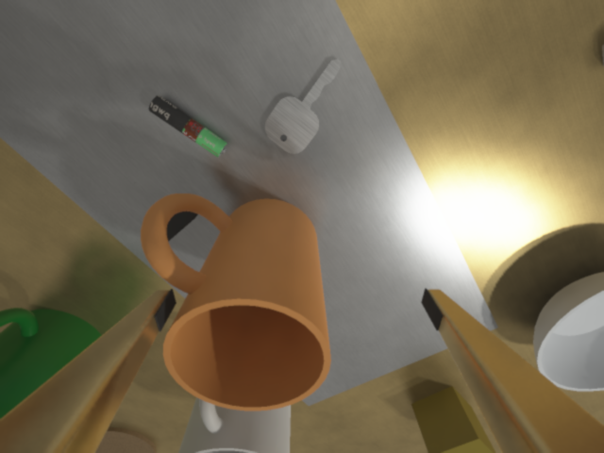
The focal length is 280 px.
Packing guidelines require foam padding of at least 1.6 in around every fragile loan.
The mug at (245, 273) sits 4.5 in from the camera.
